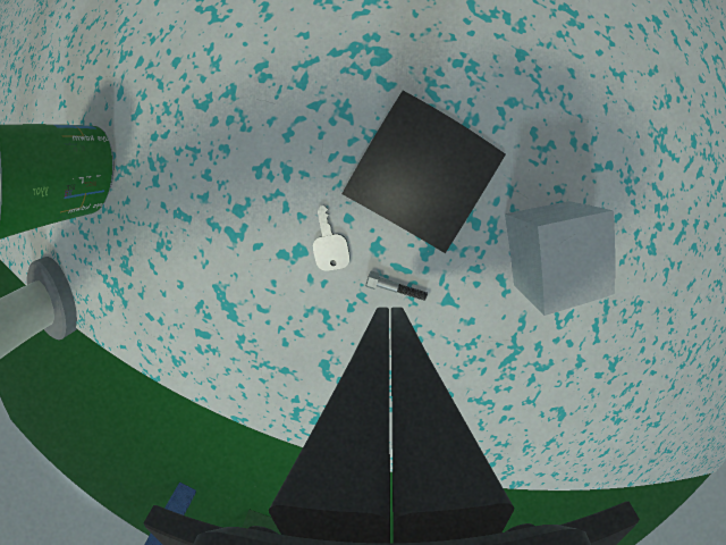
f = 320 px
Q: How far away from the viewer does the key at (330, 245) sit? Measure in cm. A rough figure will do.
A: 19cm
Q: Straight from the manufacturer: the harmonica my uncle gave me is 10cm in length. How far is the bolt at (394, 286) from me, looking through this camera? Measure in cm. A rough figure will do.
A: 19cm
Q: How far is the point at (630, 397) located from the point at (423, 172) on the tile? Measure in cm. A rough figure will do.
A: 28cm
